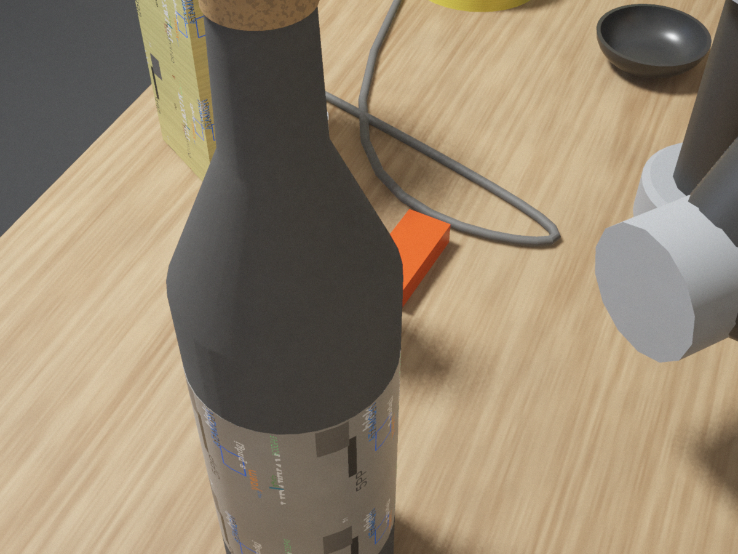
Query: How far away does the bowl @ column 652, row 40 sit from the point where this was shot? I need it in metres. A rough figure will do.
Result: about 0.72 m
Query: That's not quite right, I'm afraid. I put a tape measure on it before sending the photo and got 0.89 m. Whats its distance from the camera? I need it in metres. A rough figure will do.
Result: 0.89 m
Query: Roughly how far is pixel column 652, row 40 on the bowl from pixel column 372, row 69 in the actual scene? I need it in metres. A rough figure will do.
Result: about 0.26 m
